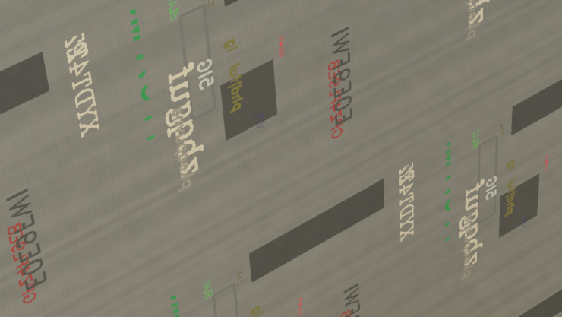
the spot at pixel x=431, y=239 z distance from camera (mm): 325
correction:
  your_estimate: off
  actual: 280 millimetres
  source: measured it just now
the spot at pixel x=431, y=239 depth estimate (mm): 280
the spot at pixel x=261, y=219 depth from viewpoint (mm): 251
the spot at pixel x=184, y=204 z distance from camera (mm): 239
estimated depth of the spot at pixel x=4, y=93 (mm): 208
